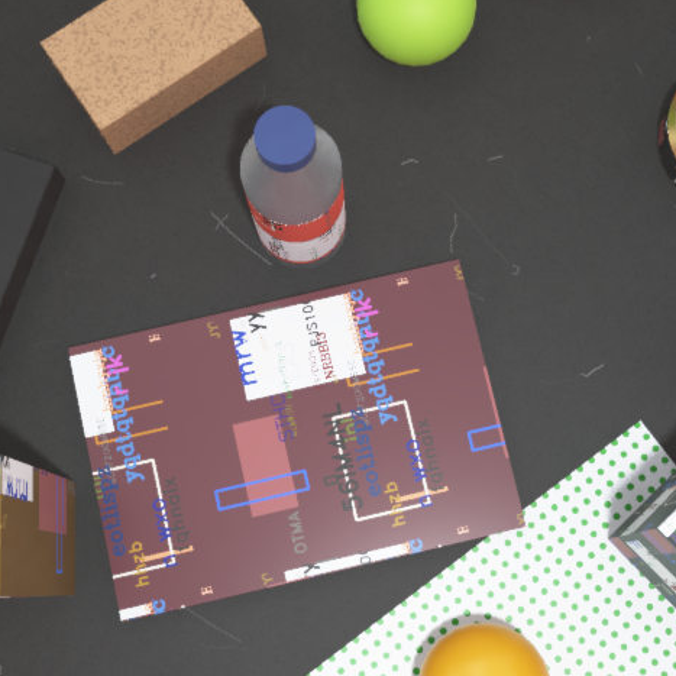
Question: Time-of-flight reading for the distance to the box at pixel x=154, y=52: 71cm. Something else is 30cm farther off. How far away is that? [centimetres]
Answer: That would be 101cm.

